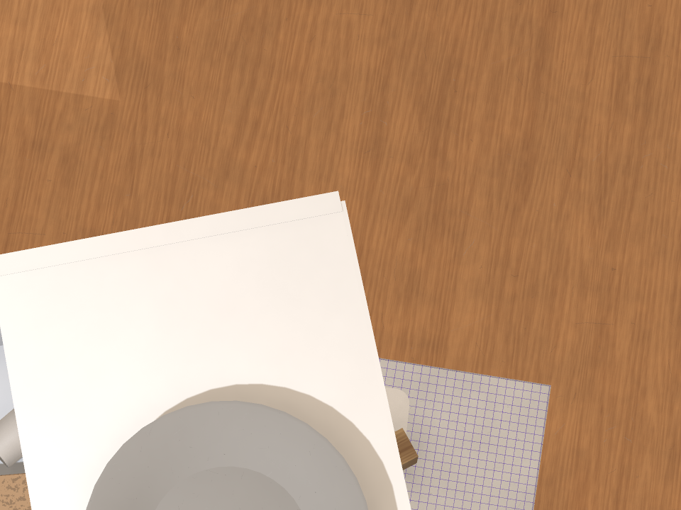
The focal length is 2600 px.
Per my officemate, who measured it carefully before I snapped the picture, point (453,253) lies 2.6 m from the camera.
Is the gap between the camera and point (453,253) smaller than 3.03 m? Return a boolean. true
